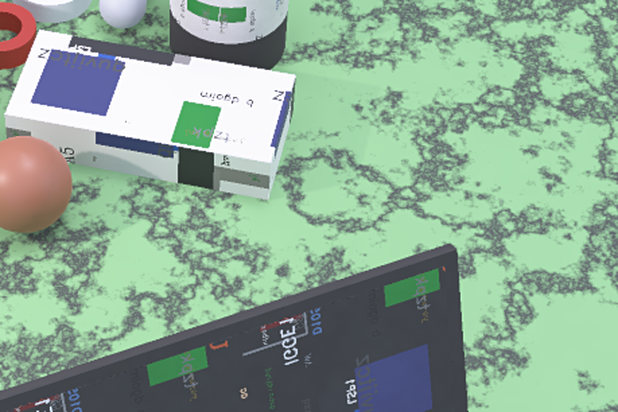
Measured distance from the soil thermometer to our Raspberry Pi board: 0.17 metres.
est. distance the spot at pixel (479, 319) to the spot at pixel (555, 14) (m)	0.31
